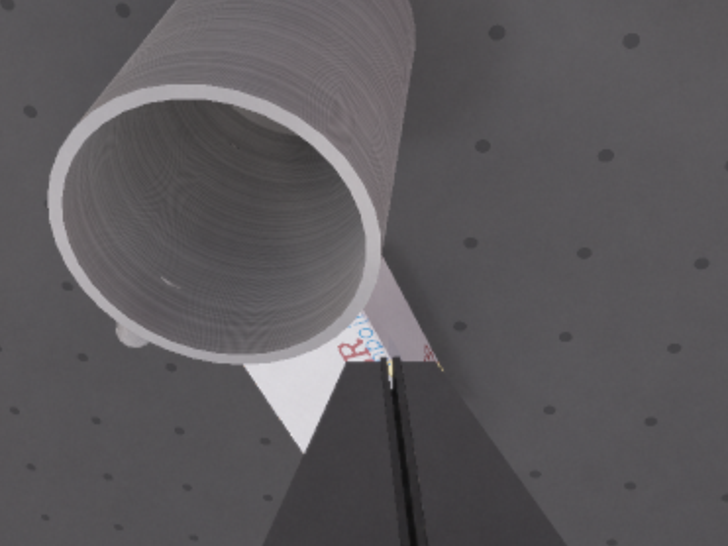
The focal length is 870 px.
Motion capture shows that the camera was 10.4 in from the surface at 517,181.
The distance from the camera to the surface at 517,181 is 10.4 in.
